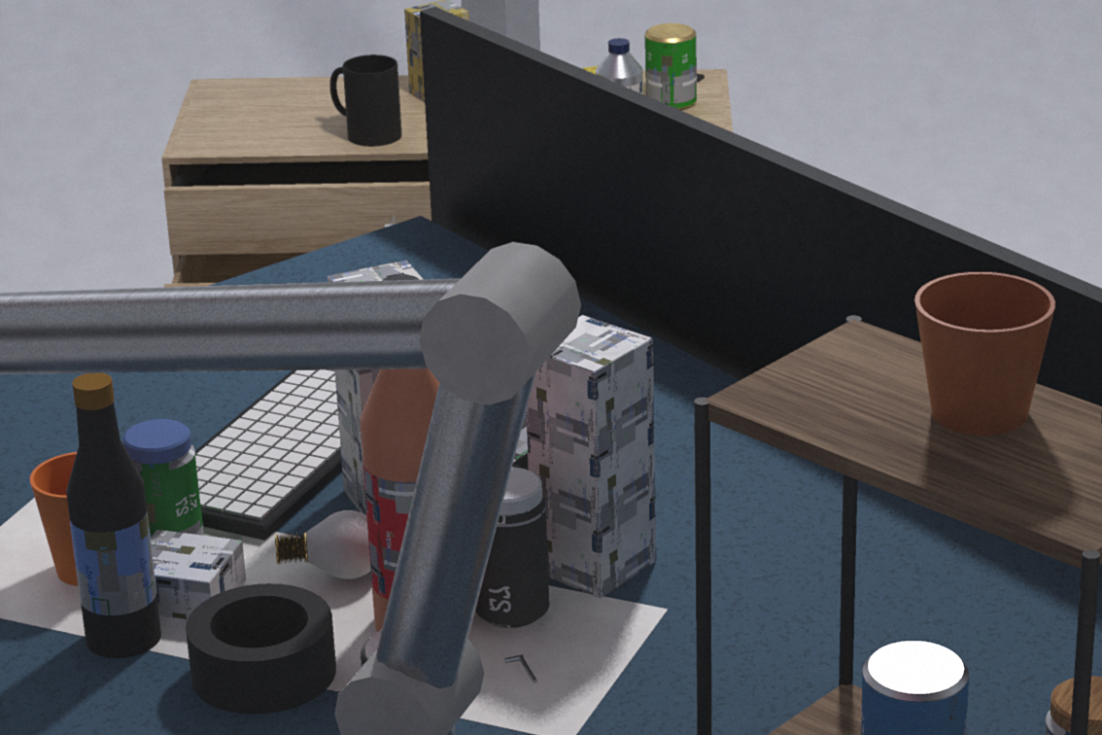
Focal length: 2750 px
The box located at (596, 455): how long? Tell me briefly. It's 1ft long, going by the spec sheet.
1ft, going by the figure you gave.

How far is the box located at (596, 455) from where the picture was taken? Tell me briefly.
It's 9.6ft away.

